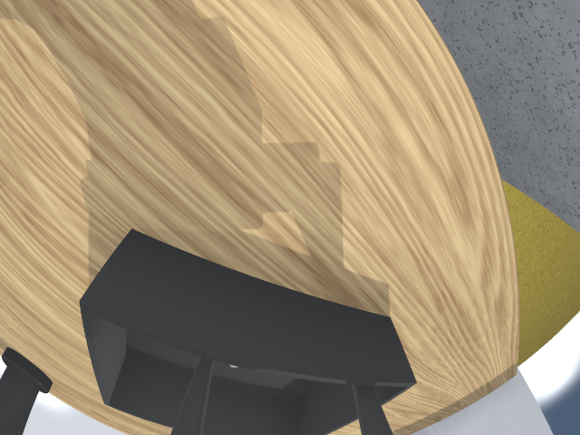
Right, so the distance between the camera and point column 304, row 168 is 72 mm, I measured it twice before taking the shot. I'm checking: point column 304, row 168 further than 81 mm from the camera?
no

